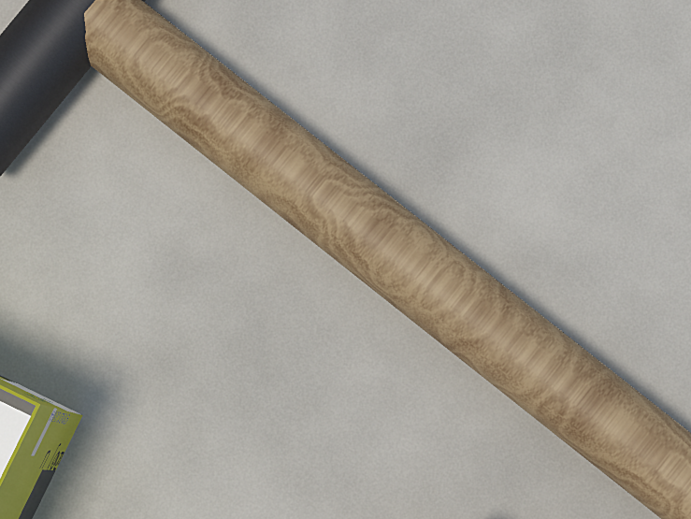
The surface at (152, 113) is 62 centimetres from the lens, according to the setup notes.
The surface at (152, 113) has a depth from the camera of 62 centimetres.
